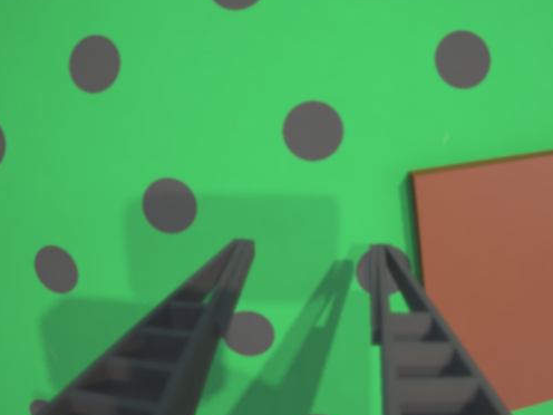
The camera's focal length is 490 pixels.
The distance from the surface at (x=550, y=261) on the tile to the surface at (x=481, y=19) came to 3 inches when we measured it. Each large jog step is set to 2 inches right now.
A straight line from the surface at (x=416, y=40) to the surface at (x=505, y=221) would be 2 inches long.
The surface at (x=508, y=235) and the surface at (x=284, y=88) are 3 inches apart.
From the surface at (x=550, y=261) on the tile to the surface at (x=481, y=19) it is 3 inches.
